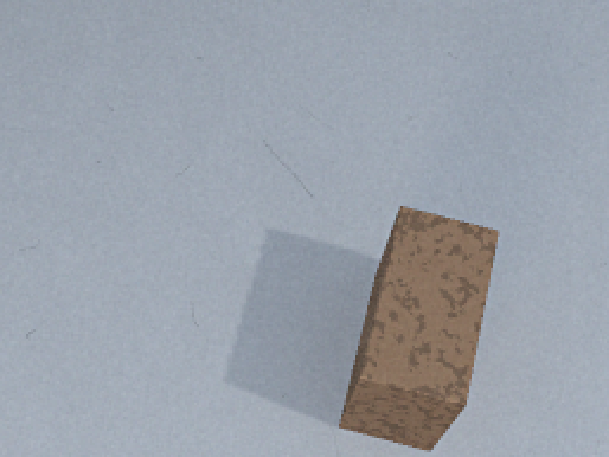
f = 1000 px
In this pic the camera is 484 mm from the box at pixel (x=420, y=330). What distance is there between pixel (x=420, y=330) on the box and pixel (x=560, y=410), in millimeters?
About 128 mm.
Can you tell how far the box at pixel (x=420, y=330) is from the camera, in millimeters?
484 mm.
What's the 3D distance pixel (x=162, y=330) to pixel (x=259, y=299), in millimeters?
About 59 mm.
